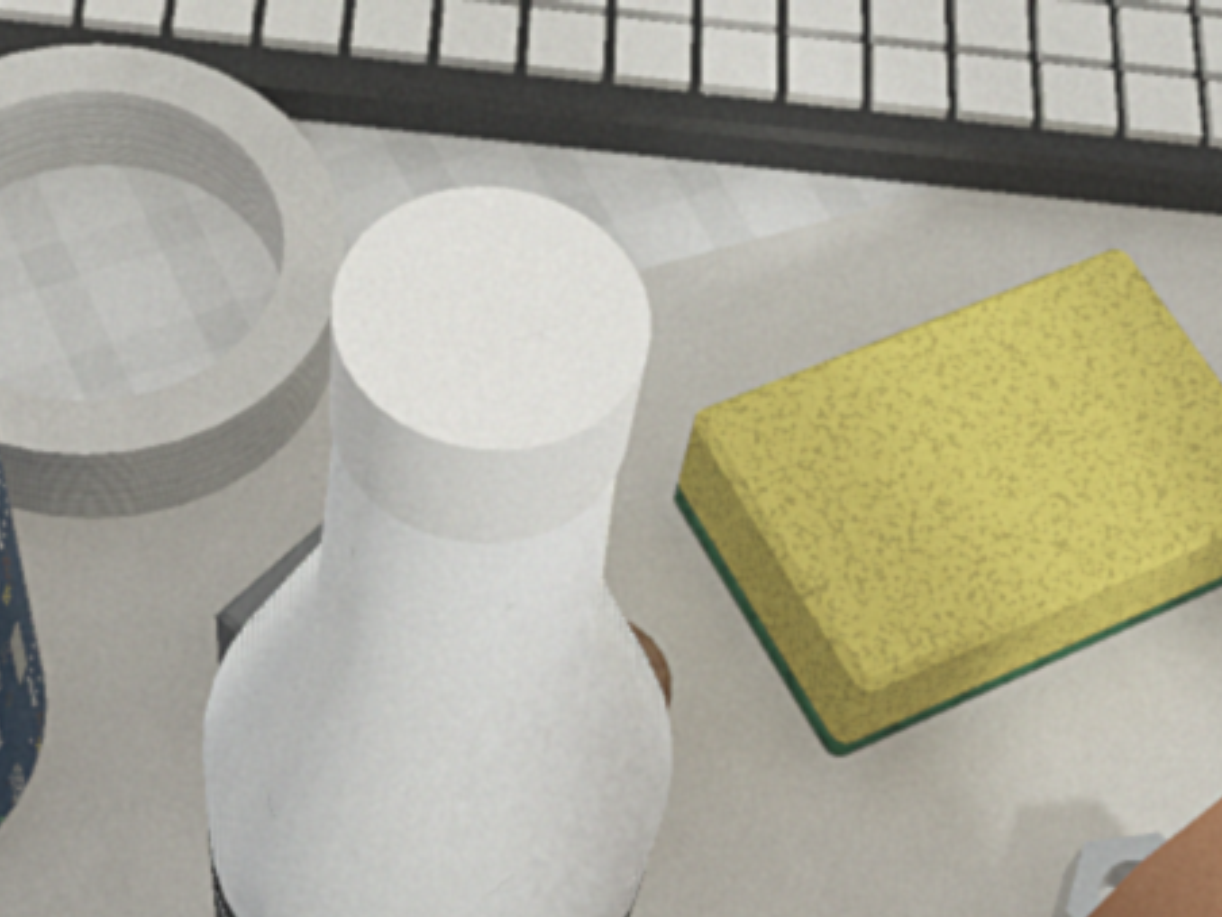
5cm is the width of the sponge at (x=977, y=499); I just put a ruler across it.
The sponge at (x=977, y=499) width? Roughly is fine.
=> 5cm
